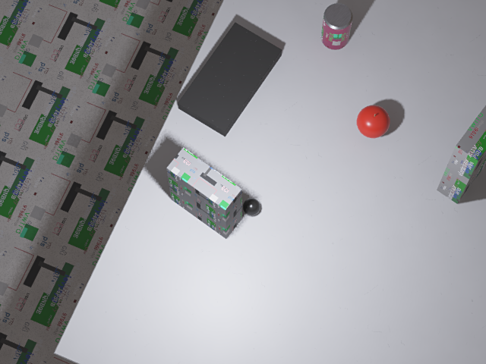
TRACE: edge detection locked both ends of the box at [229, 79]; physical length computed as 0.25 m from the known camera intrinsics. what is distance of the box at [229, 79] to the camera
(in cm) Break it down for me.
Real span = 25.0 cm (your figure)
Endpoints: (200, 121), (259, 37)
Span in the image = √((259 - 200)² + (121 - 37)²) = 103 px
Focal length ≈ 1410 px
Depth = focal length · real span / span in the image = 1410 · 25.0 / 103 = 342.2 cm
